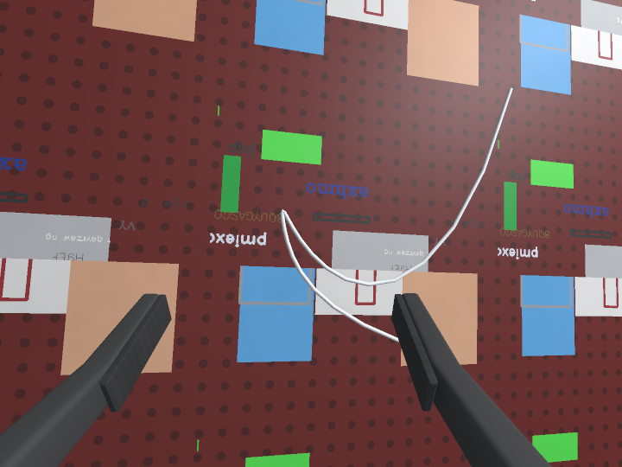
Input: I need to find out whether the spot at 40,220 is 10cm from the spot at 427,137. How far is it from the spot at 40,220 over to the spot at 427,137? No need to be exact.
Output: It's about 29cm.
